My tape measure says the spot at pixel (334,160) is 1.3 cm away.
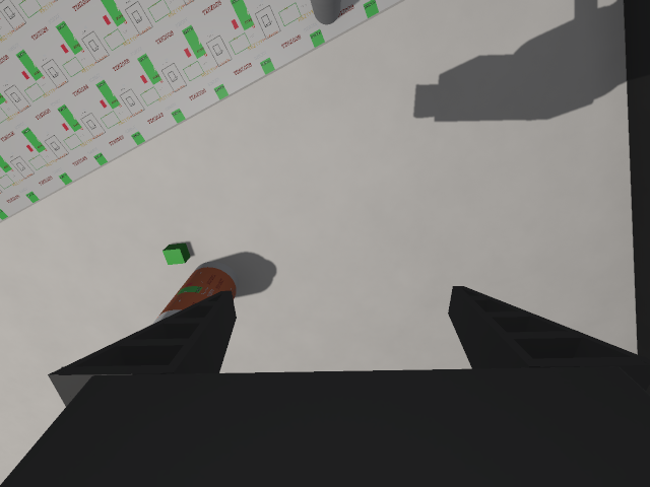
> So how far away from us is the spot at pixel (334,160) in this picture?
1.3 cm can't be right. It looks like about 34.7 cm.
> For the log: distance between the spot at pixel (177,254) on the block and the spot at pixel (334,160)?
22.6 cm
